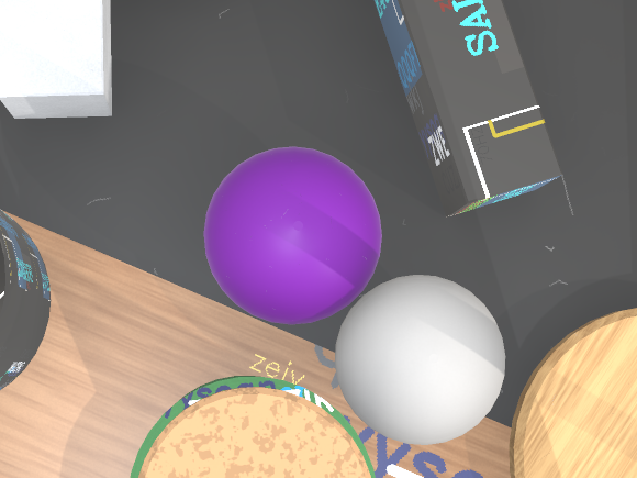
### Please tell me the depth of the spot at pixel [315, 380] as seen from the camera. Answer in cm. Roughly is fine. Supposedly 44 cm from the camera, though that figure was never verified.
52

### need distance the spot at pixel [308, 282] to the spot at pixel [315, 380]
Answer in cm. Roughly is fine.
7

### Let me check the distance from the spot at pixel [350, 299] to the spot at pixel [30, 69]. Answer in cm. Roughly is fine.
15

